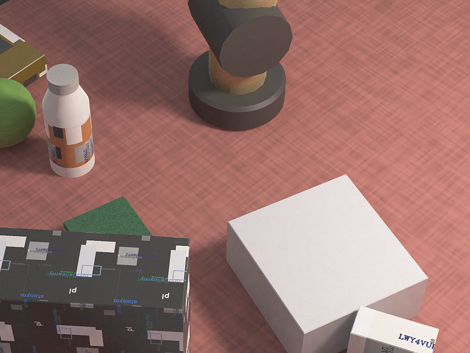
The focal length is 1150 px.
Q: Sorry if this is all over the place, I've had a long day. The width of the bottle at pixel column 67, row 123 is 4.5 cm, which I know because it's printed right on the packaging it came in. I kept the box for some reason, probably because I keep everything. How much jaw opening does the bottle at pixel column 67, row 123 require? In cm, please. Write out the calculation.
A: True size: about 4.5 cm (your figure)
No estimate is needed, so the answer is 4.5 cm.
